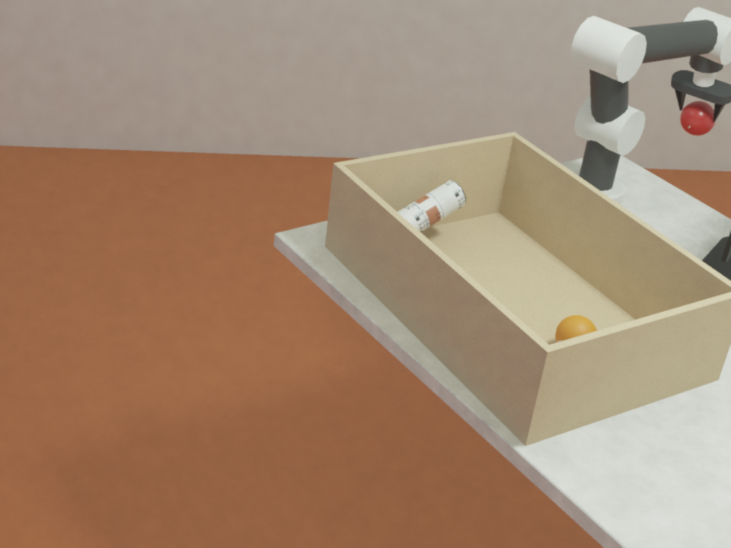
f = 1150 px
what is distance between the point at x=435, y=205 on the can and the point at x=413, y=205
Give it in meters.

Approximately 0.04 m.

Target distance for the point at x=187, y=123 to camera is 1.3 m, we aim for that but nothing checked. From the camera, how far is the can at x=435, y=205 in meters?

2.05 m, roughly.

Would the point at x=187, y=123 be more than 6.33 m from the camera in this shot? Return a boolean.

false

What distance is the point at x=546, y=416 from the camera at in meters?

The camera is 1.66 m from the point at x=546, y=416.

